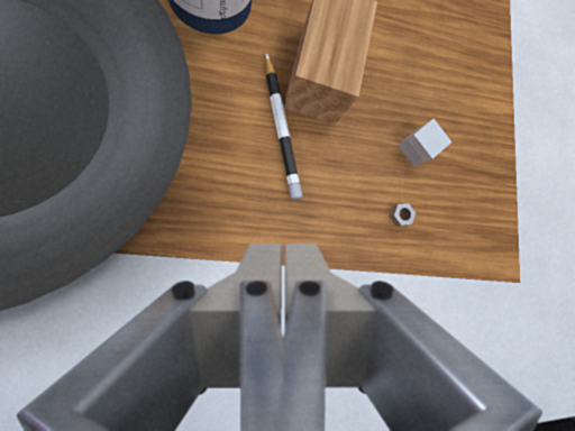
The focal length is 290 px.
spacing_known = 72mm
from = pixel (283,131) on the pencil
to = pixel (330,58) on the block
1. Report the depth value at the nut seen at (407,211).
294mm
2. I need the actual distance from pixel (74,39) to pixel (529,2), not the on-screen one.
518mm
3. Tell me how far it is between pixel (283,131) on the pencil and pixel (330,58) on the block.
72mm
